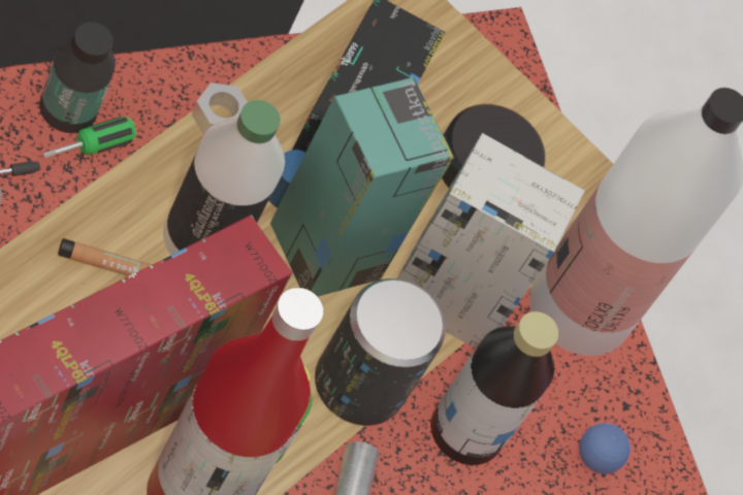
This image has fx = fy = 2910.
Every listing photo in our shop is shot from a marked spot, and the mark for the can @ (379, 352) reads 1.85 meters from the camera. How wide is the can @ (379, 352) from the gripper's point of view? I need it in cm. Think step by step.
Depth ~ 185.0 cm, as given
Endpoints: (338, 327), (420, 377)
Apparent size = sqrt((420 - 338)**2 + (377 - 327)**2) = 96 px
True size = depth * apparent size / focal length = 185.0 * 96 / 2910 = 6.1 cm
